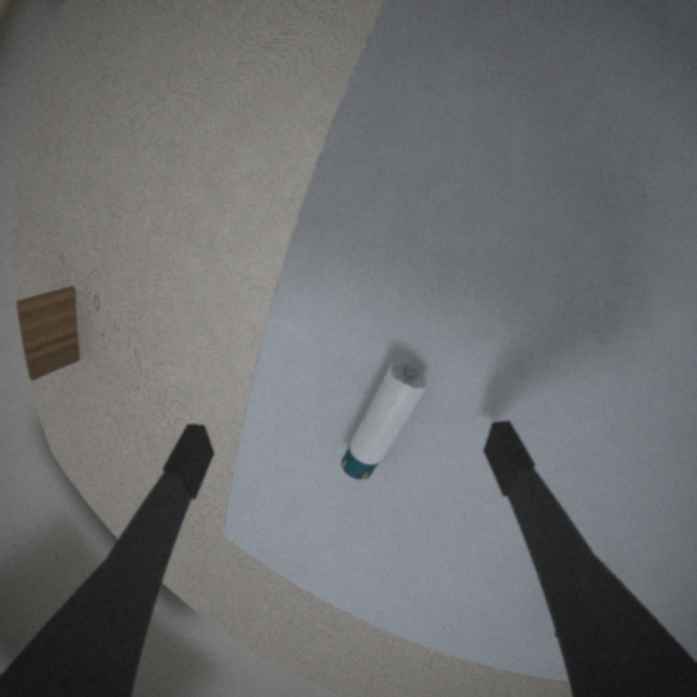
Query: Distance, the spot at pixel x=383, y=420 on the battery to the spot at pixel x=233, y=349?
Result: The distance is about 1.002 metres.
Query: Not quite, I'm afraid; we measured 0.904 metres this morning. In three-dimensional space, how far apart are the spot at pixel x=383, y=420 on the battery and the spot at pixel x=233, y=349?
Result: Based on your figure, 0.904 metres.
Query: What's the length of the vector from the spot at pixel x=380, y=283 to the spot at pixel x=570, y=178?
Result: I get 0.067 metres.
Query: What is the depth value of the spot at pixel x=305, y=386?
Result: Depth: 0.126 metres.
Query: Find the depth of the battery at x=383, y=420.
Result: That's 0.101 metres.
